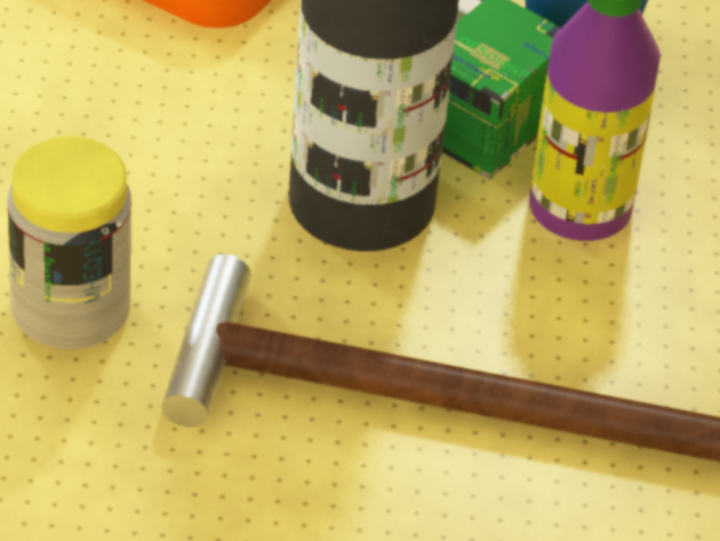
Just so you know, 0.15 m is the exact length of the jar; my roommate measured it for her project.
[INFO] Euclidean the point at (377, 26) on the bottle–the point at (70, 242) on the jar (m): 0.25
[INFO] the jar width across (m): 0.08
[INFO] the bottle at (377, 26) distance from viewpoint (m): 2.12
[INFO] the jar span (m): 0.15
